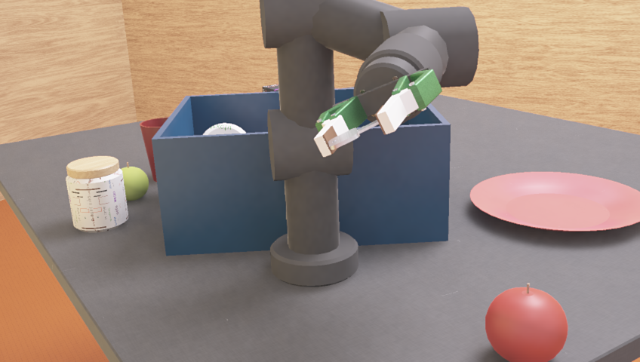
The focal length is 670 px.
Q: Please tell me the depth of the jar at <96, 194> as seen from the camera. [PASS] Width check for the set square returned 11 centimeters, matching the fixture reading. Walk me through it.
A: Actual span ≈ 8.1 cm
Opposite edges: (70, 198), (124, 189)
Apparent span = √((124 − 70)² + (198 − 189)²) = 55 px
Distance = focal length × actual span / apparent span = 670 × 8.1 / 55 = 98.7 cm
